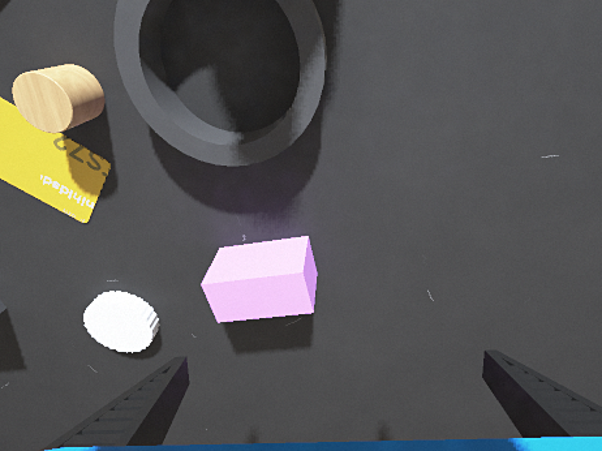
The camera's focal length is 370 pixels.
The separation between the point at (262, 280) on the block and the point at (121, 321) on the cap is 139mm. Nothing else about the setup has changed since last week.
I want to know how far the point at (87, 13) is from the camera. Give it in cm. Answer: 19.1 centimeters.
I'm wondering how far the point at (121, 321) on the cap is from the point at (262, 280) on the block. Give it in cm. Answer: It comes to 13.9 centimeters.
